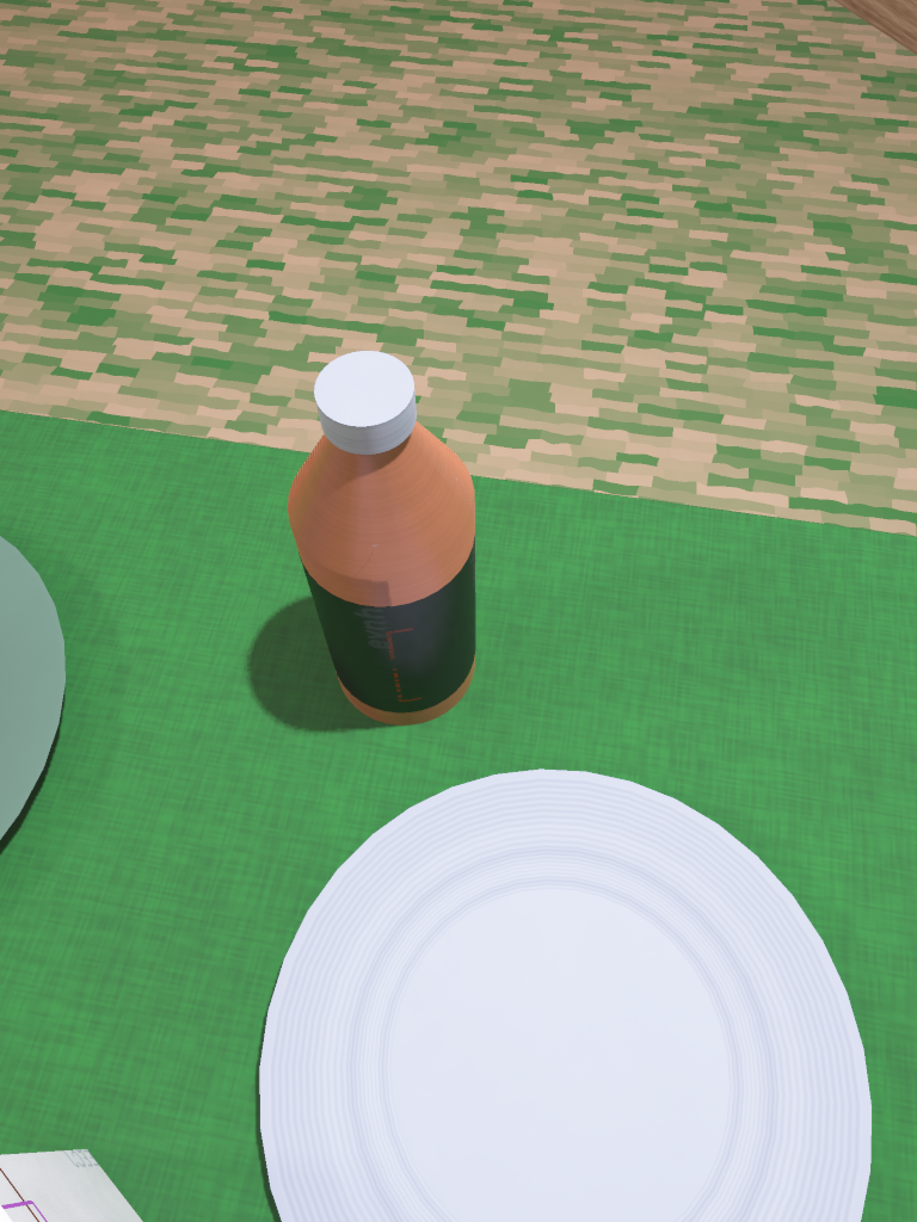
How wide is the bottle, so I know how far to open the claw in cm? 6.3 cm
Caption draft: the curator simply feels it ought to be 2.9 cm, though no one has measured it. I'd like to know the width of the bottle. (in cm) 6.3 cm
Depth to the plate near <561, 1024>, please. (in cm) 35.9 cm
